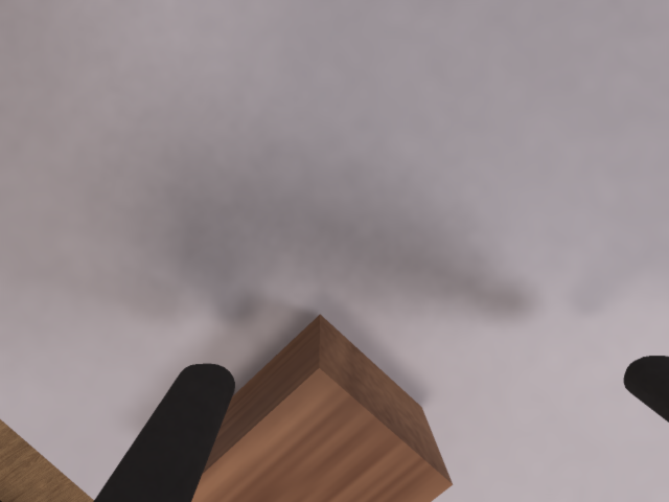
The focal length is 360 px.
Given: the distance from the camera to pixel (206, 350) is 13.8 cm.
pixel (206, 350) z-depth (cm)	13.8
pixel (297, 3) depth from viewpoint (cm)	11.1
